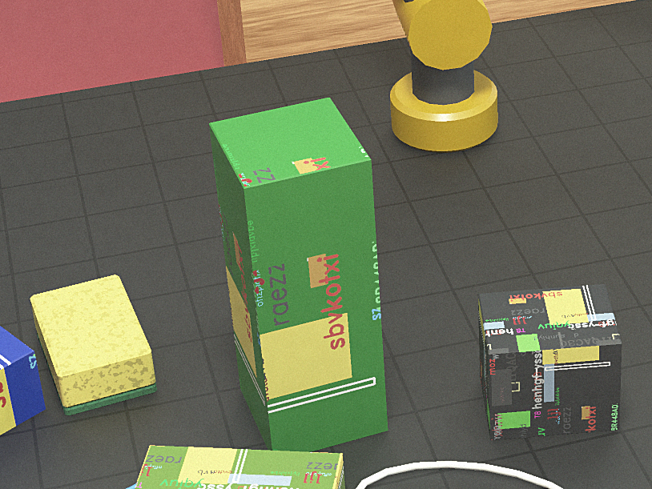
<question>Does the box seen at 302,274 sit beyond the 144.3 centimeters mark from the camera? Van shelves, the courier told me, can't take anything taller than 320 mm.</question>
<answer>no</answer>
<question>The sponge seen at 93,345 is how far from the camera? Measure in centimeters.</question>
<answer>112.2 centimeters</answer>
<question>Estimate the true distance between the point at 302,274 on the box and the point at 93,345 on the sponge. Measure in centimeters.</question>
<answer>18.7 centimeters</answer>
